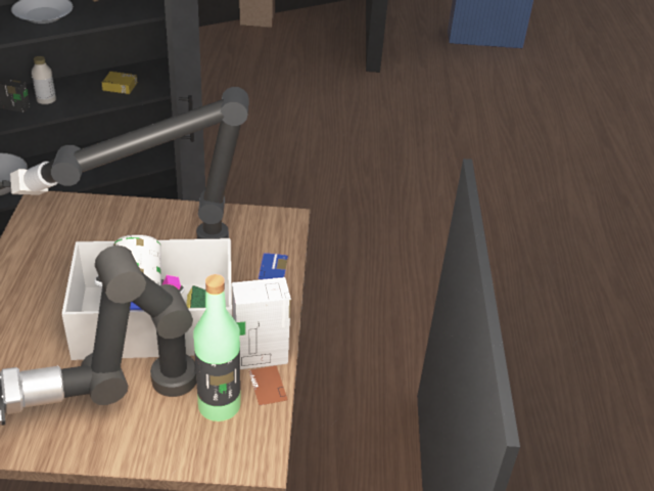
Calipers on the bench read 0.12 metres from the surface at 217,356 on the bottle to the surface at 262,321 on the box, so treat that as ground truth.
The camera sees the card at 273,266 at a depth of 1.42 metres.
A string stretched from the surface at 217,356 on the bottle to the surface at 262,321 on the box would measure 0.12 metres.
